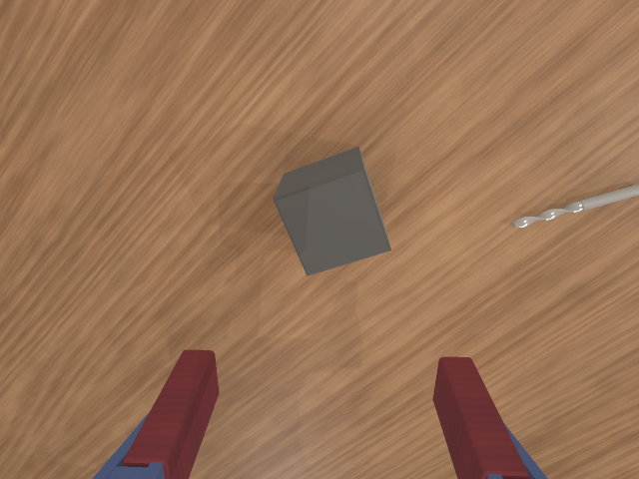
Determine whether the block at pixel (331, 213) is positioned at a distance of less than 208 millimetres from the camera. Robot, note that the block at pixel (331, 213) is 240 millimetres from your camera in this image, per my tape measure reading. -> no
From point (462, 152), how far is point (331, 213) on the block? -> 110 millimetres
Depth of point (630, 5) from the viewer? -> 237 millimetres
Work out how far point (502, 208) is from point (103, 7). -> 301 millimetres
